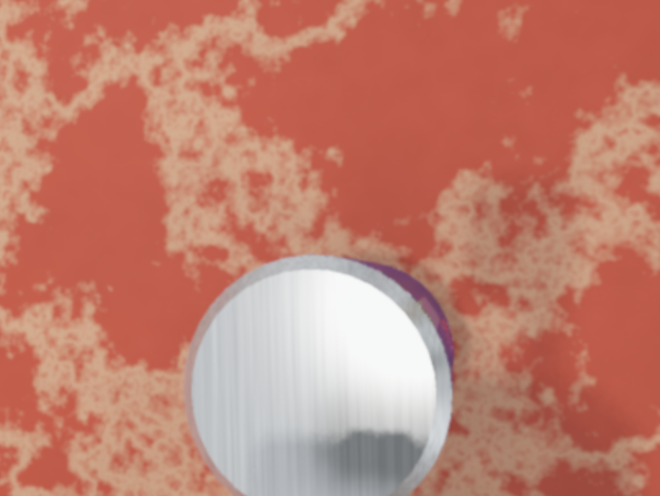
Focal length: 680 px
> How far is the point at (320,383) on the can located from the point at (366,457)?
approx 2.2 cm
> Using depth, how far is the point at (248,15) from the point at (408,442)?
Close to 20.5 cm.
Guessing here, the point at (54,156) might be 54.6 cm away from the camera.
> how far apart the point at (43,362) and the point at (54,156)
Approximately 9.5 cm.
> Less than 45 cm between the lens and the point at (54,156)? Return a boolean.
true
